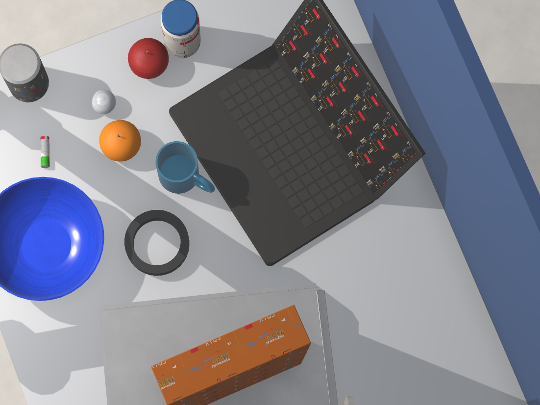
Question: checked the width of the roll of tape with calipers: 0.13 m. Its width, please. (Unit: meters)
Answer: 0.13 m

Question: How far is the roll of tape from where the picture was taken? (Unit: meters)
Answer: 3.19 m

